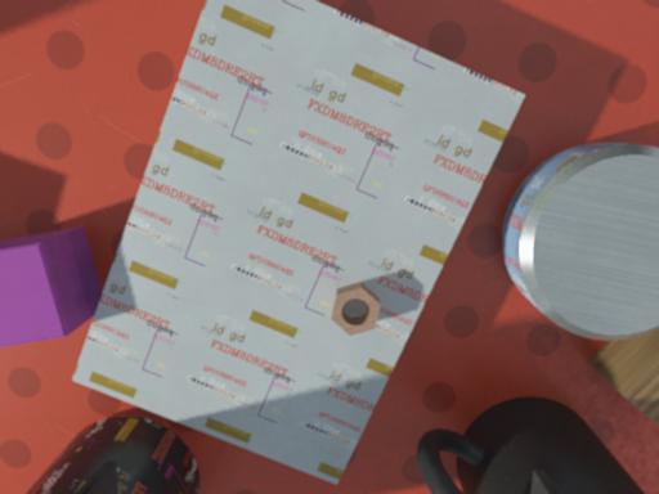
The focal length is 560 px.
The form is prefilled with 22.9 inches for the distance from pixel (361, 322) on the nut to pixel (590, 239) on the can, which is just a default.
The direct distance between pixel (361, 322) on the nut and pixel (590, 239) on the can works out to 4 inches.
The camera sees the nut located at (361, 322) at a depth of 9.6 inches.
